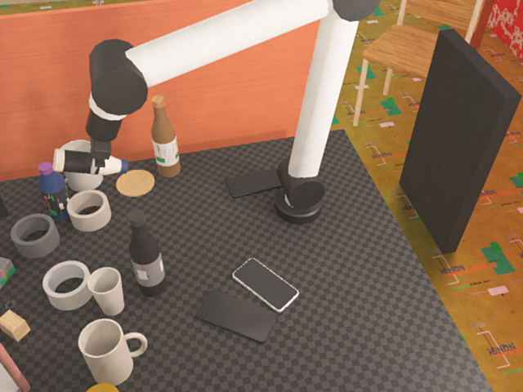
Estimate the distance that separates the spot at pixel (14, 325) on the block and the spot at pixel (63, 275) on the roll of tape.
approx 5.9 inches
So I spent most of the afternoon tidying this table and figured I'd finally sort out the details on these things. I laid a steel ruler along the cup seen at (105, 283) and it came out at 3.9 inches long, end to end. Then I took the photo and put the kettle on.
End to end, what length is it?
I'll go with the given 3.9 inches.
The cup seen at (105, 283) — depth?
The depth is 43.4 inches.
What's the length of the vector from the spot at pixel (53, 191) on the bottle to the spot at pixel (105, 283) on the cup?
It comes to 11.1 inches.
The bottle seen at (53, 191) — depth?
It's 48.5 inches away.
